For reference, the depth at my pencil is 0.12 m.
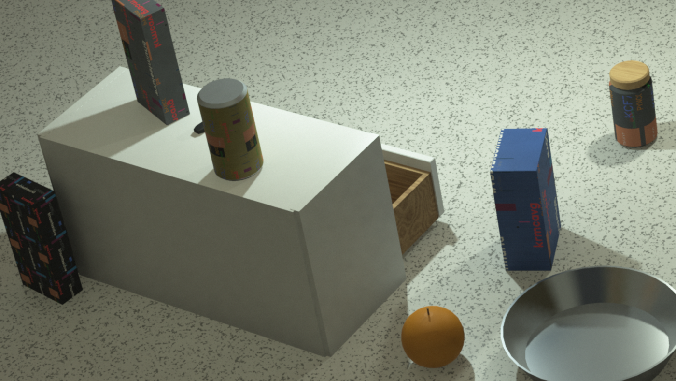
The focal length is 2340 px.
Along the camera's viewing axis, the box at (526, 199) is 3.1 m out.
